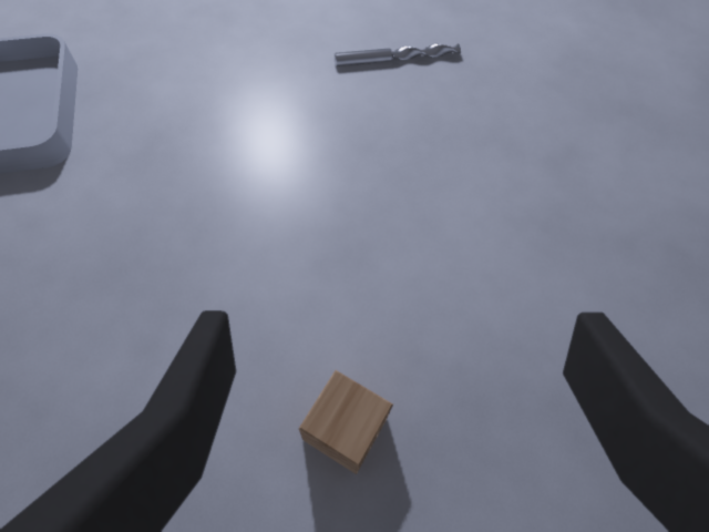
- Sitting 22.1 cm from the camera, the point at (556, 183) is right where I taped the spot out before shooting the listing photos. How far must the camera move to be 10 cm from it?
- 12.1 cm
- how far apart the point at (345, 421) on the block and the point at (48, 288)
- 12.5 cm
